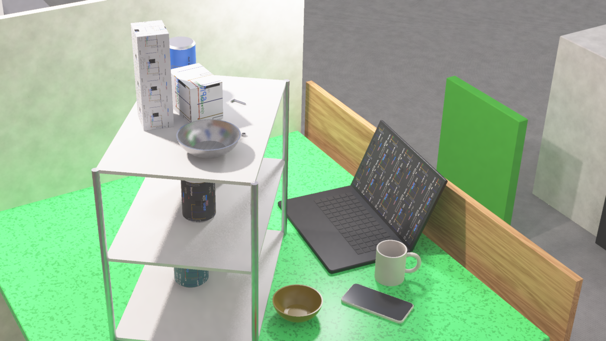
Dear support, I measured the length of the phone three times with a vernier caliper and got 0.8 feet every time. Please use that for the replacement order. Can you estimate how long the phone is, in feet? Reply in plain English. The span of the phone along its longest direction is 0.8 feet.
